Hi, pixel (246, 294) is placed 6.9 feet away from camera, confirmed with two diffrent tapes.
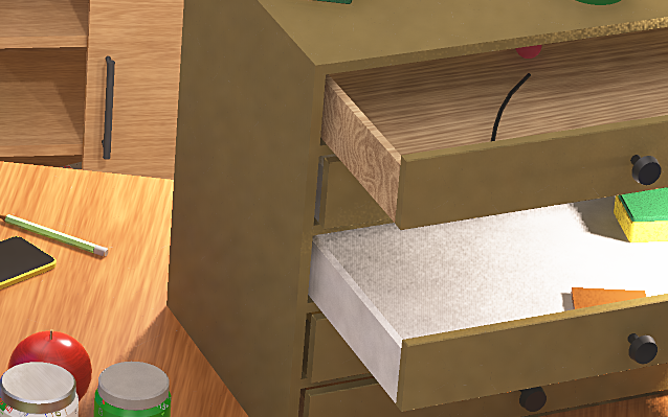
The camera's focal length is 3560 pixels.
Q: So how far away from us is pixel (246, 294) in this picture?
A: 6.9 feet.
